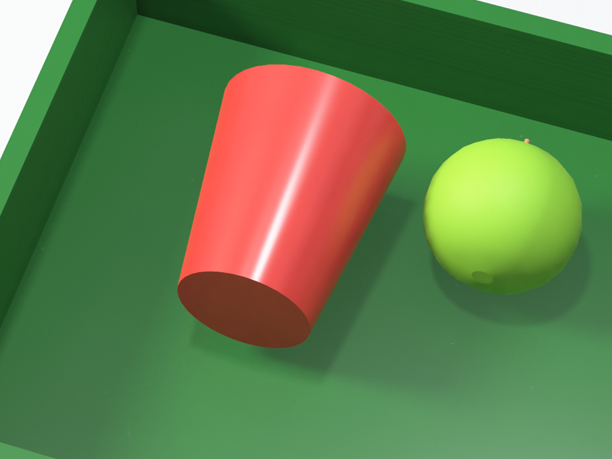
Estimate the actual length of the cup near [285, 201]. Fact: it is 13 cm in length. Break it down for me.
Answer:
True size = 13.0 cm (from the question)
There's nothing to calculate: the length is 13.0 cm.
